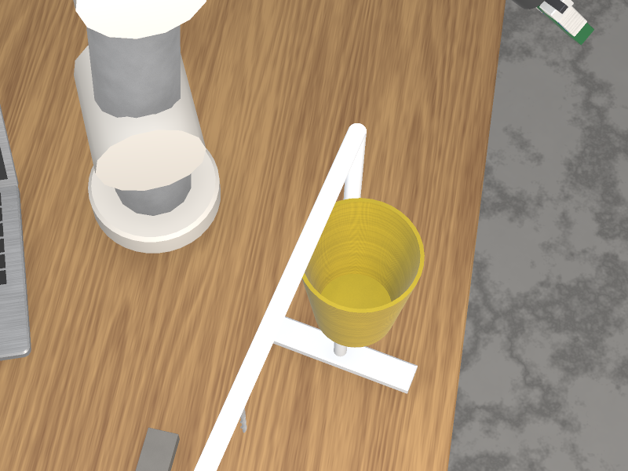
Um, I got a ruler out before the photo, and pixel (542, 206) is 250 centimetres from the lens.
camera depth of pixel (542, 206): 250 centimetres
